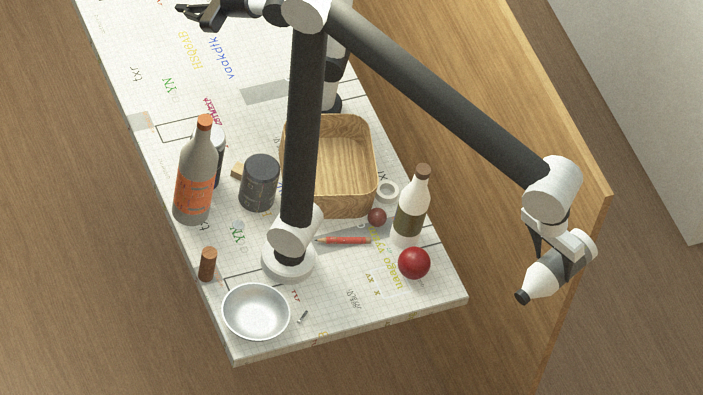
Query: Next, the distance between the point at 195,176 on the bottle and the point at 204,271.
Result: Going straight from the point at 195,176 on the bottle to the point at 204,271 covers 0.19 meters.
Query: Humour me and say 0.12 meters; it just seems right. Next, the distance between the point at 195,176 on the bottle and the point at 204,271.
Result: From the point at 195,176 on the bottle to the point at 204,271 it is 0.19 meters.
